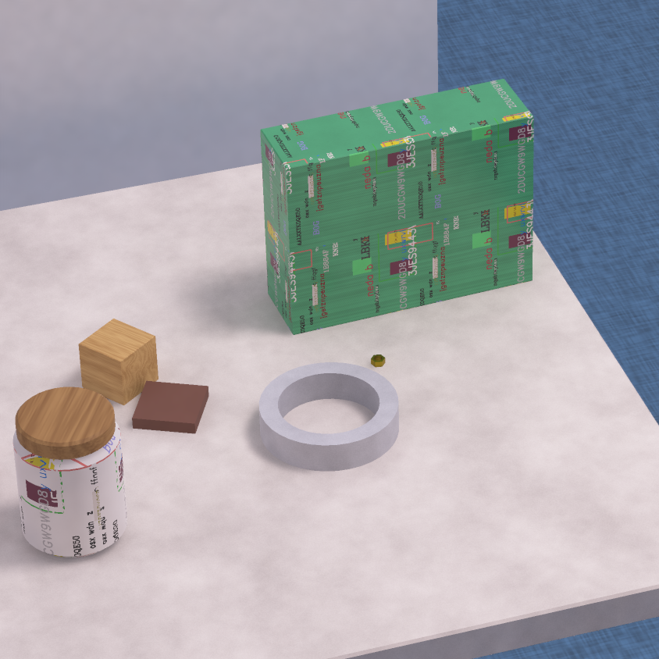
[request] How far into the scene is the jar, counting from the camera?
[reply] 2.34 m
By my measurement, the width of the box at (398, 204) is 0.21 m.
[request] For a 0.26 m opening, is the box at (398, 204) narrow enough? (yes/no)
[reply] yes
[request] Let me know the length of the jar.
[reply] 0.12 m
